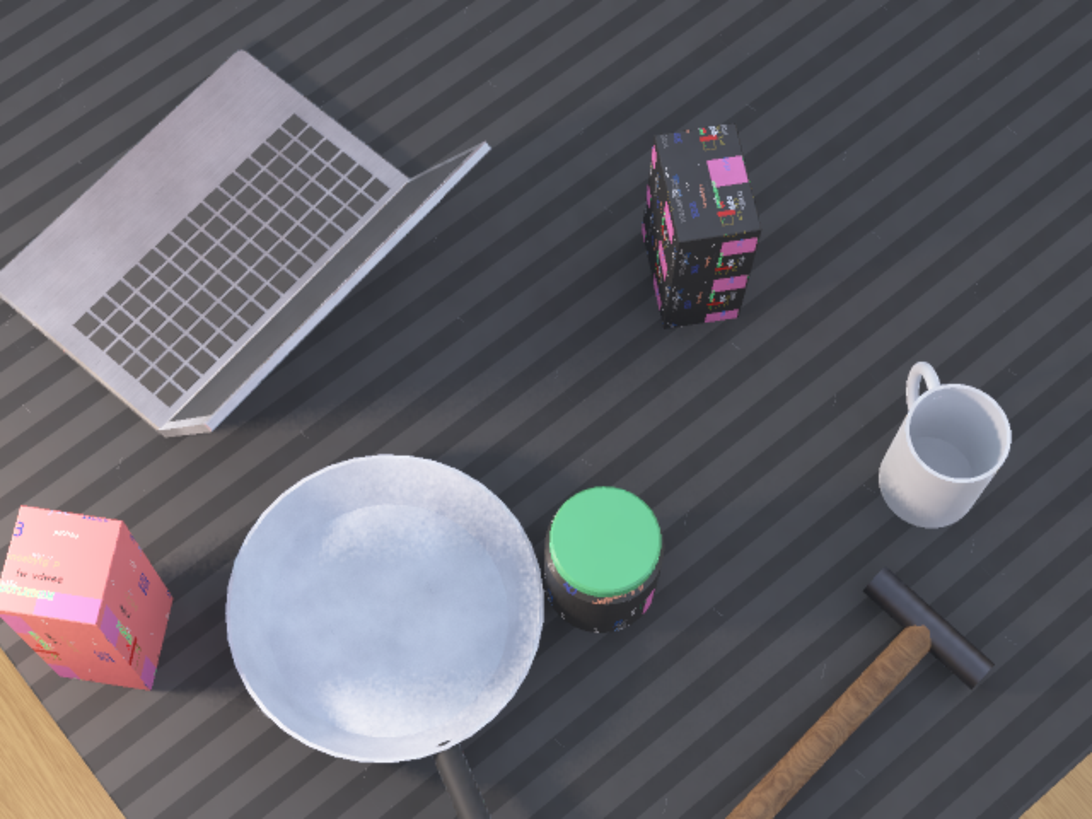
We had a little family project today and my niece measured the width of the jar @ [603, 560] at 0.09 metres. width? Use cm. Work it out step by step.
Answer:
True size ≈ 9.0 cm, as given
So the width is 9.0 cm.
